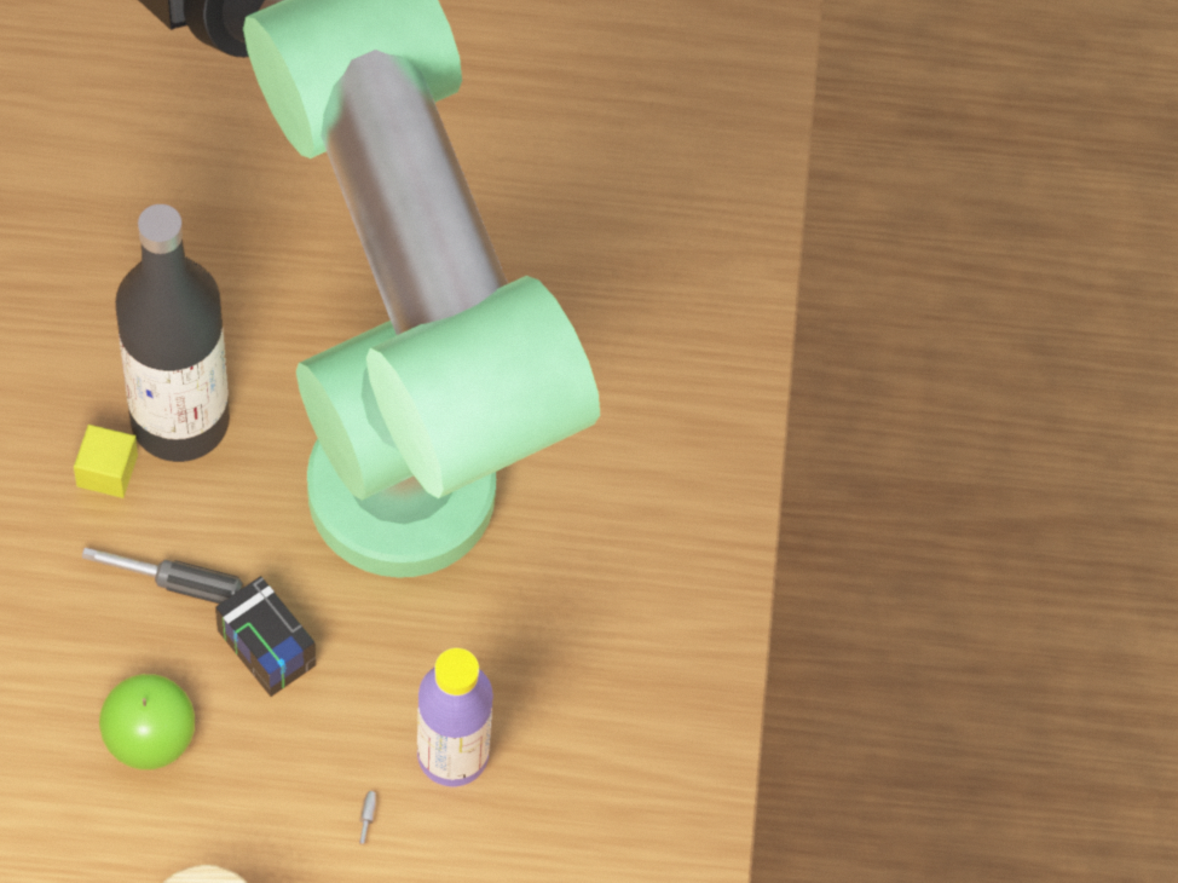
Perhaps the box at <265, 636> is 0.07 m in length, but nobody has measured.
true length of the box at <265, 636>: 0.08 m.
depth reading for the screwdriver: 2.83 m.
